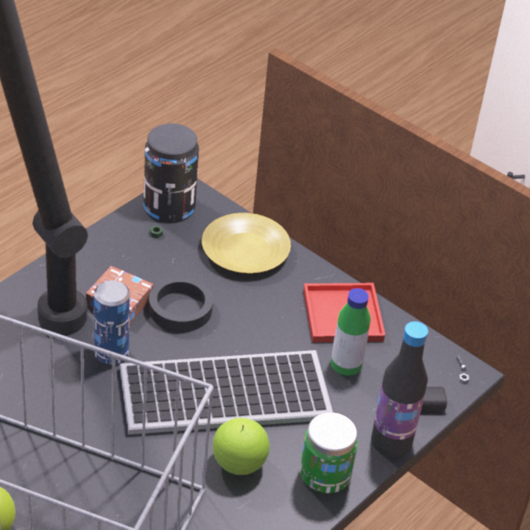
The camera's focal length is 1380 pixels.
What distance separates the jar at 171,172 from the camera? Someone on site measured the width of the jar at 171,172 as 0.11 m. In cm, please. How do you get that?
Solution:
Physical span = 11.0 cm (from the question)
Endpoints: (144, 171), (196, 173)
Span in the image = √((196 − 144)² + (173 − 171)²) = 52 px
Distance from the camera = focal length × physical span / span in the image = 1380 × 11.0 / 52 = 291.9 cm
